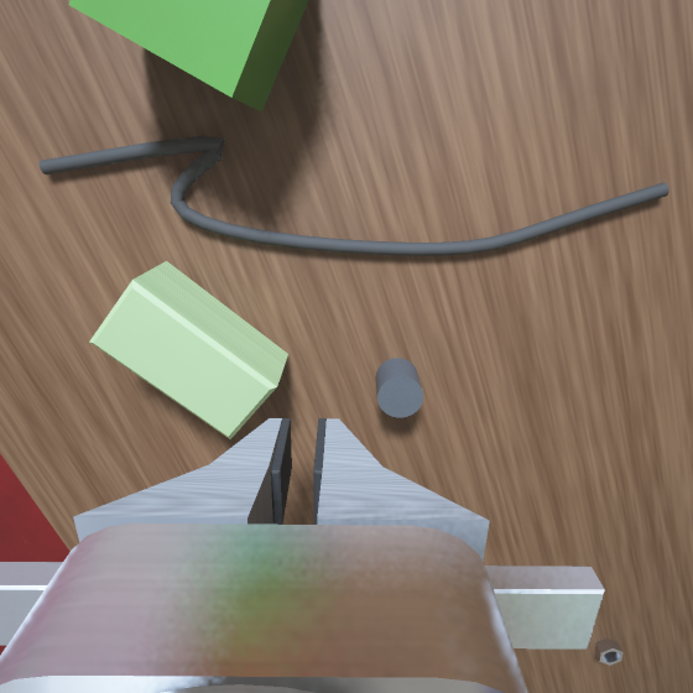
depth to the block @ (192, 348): 140 millimeters
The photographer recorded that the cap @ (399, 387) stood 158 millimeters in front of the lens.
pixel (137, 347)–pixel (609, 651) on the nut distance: 234 millimeters
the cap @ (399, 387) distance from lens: 158 millimeters
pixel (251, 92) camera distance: 123 millimeters
